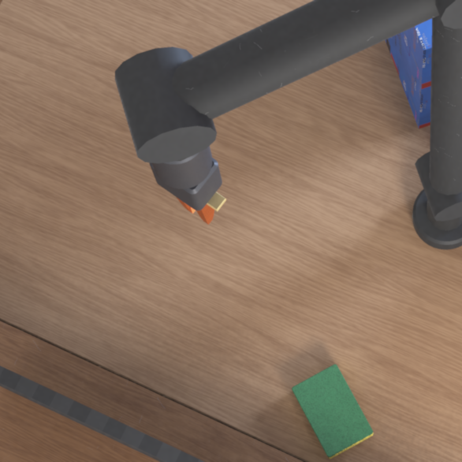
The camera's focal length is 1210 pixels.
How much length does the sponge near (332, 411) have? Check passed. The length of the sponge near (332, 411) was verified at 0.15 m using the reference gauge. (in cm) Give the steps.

Physical size: about 15.0 cm (as stated)
No estimate is needed, so the answer is 15.0 cm.
